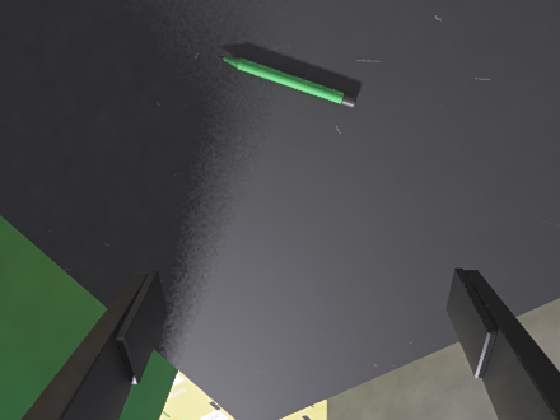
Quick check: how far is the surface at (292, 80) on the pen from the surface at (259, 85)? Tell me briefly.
approx 3 cm
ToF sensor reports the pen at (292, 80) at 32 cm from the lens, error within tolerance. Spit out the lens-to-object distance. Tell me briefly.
From what you told me, 32 cm.
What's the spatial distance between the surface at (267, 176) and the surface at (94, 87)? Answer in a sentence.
I get 15 cm.
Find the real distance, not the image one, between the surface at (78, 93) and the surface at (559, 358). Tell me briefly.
65 cm
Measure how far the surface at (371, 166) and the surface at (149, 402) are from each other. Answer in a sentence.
It comes to 59 cm.
